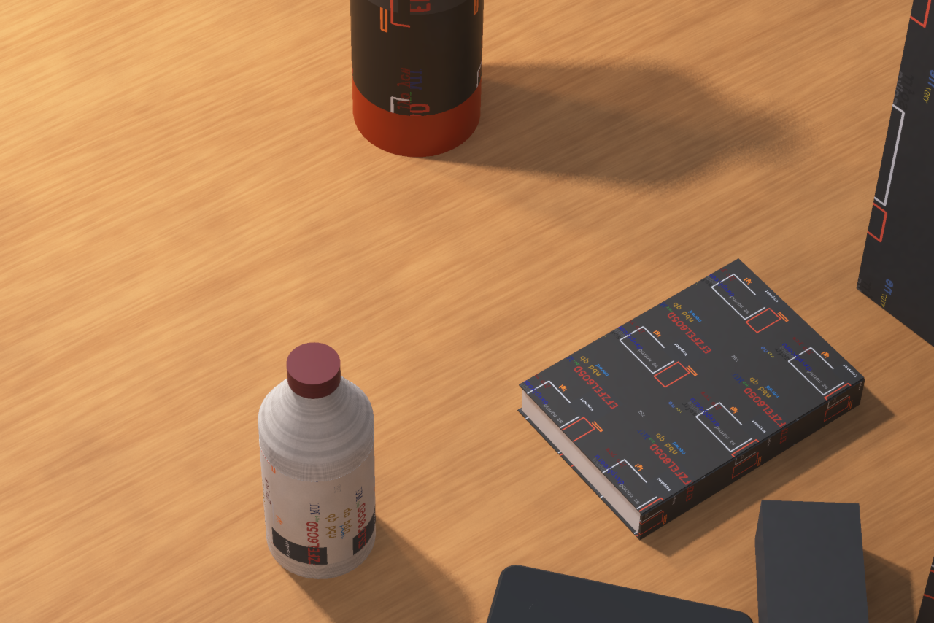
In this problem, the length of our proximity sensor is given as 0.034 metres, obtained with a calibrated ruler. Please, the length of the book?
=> around 0.18 metres
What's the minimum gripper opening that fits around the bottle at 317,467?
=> around 0.06 metres
